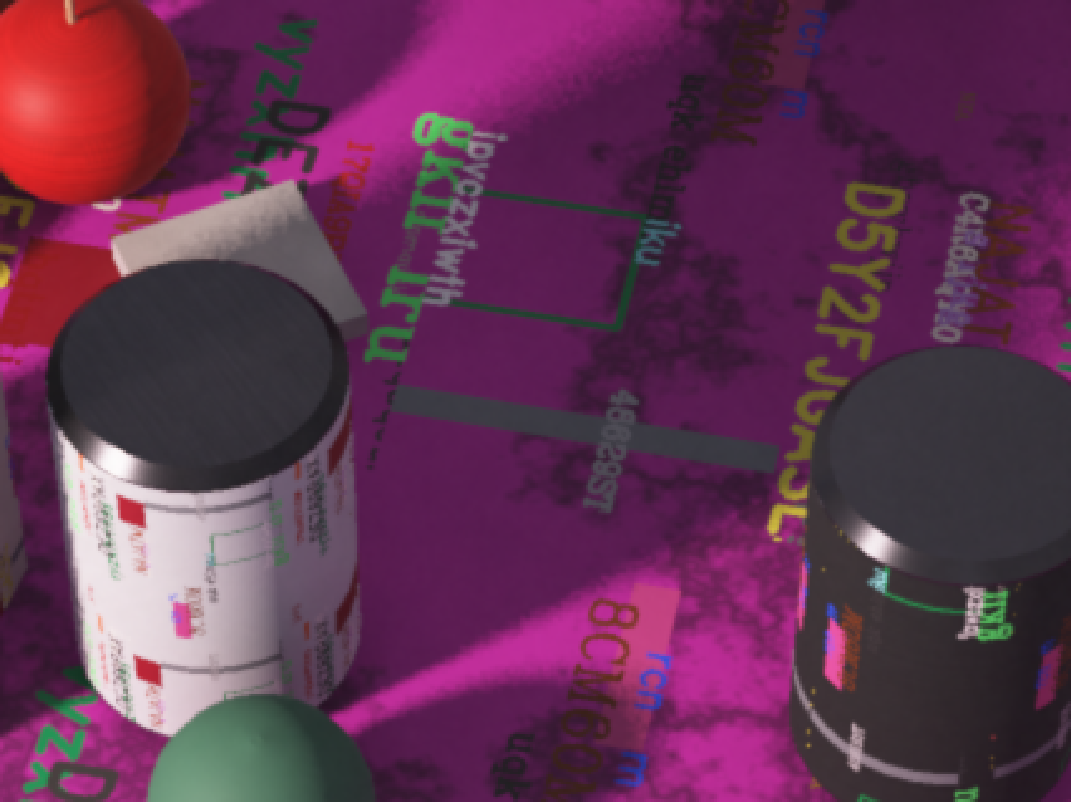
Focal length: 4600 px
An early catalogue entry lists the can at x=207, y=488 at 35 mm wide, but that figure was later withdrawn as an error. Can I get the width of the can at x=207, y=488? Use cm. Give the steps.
Depth ≈ 112.8 cm
Opposite edges: (61, 512), (353, 475)
Apparent size = √((353 - 61)² + (512 - 475)²) = 294 px
Actual size = depth × apparent size / focal length = 112.8 × 294 / 4600 = 7.2 cm
